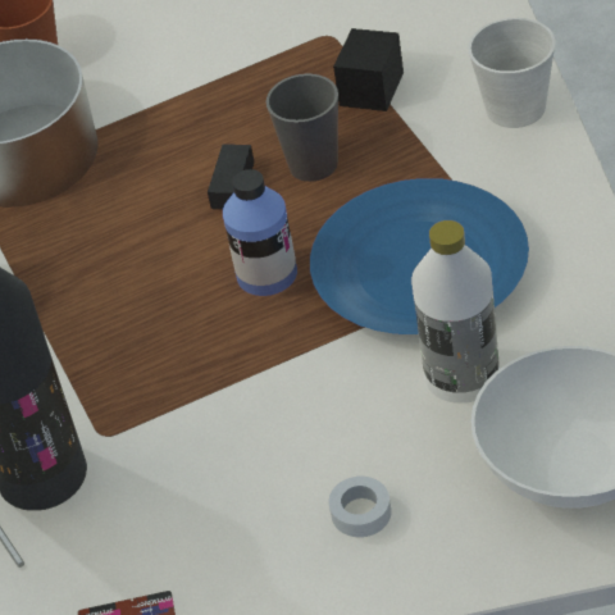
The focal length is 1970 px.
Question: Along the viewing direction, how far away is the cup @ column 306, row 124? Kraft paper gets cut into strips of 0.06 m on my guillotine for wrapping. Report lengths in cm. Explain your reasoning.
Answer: True size ~ 6.4 cm
Opposite edges: (274, 128), (337, 128)
Size in the image = 337 - 274 = 63 px
Depth = focal length * true size / size in the image = 1970 * 6.4 / 63 = 200.1 cm
